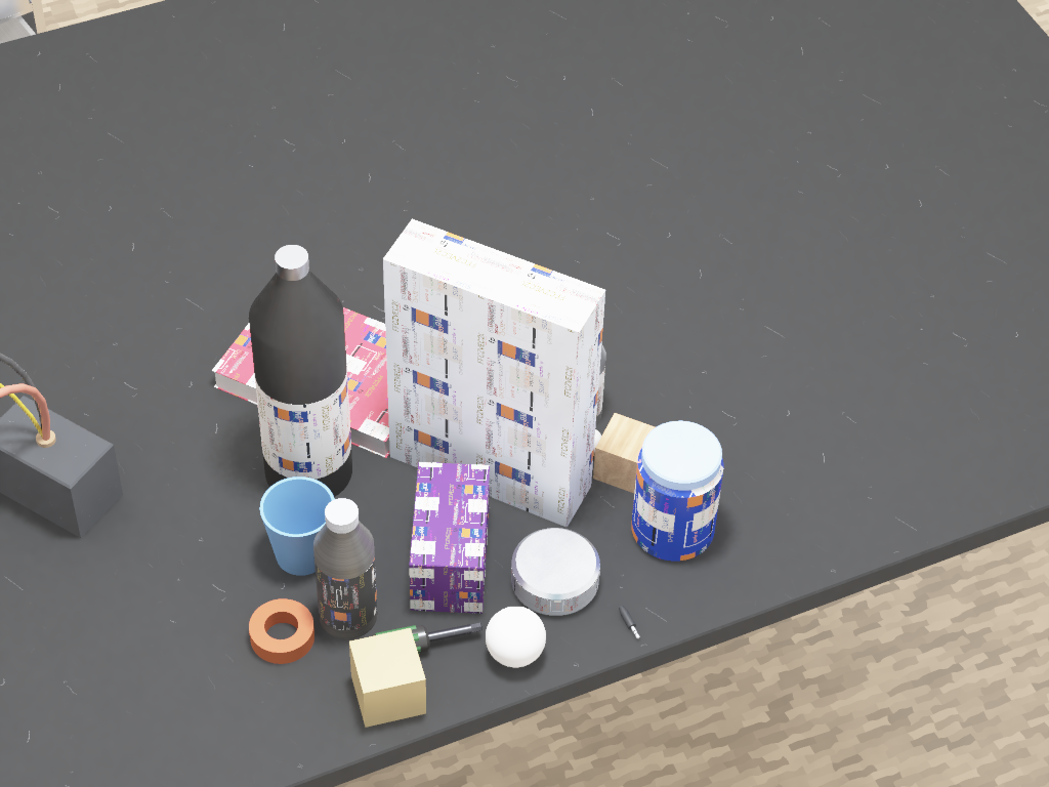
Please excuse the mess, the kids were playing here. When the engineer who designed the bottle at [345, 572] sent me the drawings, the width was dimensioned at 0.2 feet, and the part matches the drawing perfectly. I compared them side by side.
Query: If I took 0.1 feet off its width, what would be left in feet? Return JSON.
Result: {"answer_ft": 0.1}
